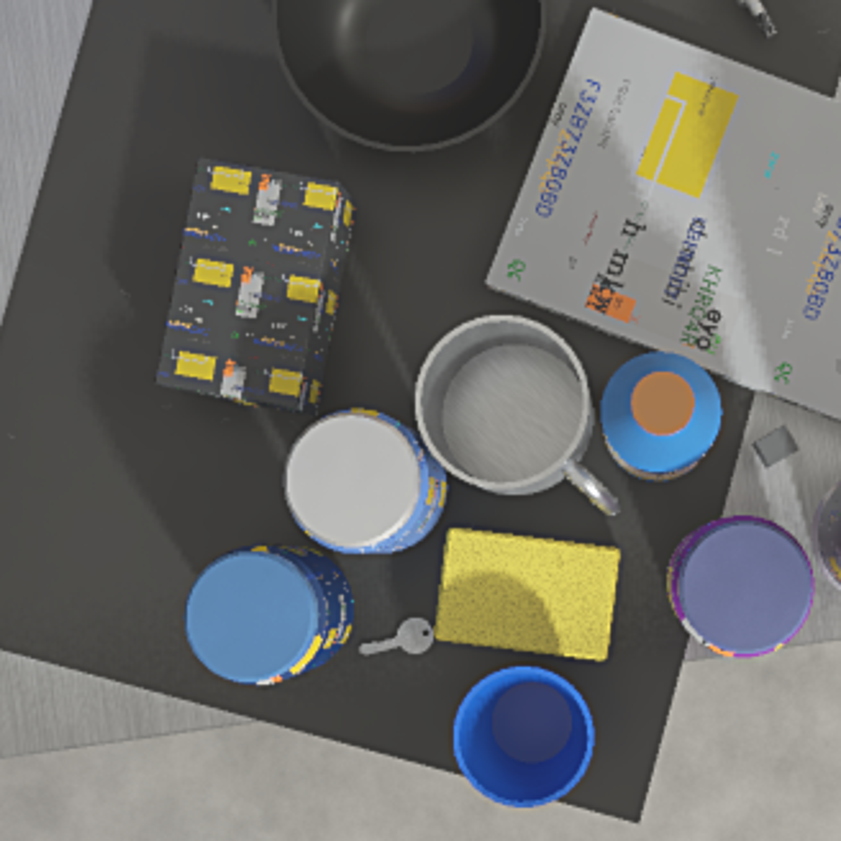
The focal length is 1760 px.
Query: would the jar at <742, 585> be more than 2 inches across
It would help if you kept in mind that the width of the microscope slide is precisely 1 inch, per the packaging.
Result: Yep.
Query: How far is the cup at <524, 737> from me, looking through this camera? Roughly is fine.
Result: 39 inches.
